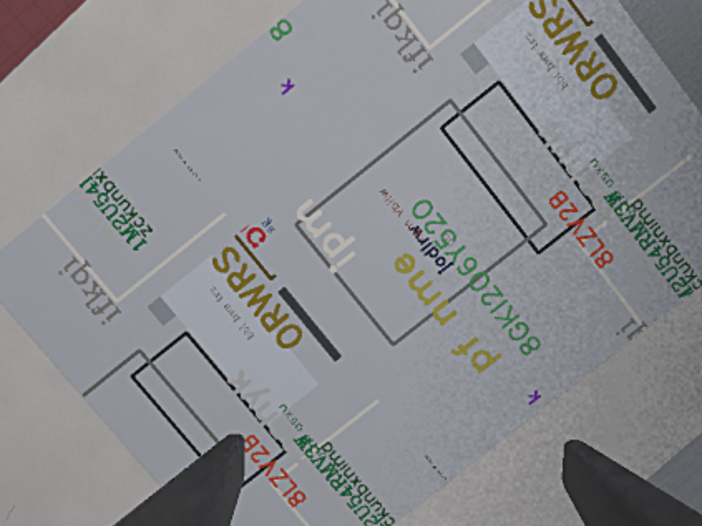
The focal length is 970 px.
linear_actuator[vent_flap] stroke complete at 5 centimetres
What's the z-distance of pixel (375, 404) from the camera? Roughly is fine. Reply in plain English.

I'd say 44 centimetres.

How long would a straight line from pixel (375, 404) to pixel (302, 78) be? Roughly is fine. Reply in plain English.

Around 15 centimetres.

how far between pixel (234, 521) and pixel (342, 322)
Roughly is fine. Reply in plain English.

Estimated: 11 centimetres.

